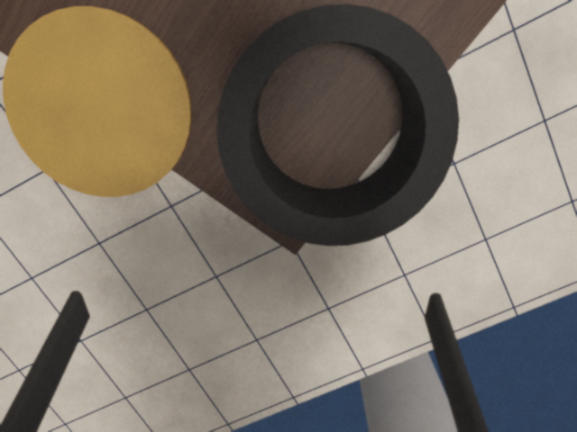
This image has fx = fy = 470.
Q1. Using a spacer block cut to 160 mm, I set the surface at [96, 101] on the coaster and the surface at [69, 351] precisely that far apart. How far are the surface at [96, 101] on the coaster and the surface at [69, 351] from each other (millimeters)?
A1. 160 mm

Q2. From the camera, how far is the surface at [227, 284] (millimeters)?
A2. 282 mm

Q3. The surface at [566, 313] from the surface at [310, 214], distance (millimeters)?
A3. 1165 mm

